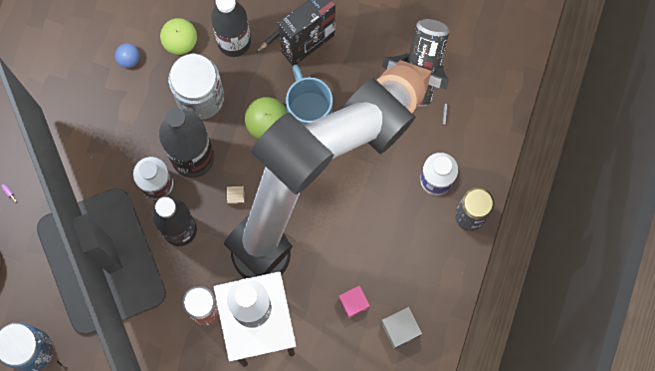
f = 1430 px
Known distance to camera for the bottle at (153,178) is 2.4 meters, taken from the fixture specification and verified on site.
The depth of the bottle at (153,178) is 2.4 meters.
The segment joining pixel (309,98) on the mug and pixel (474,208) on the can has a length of 0.4 meters.
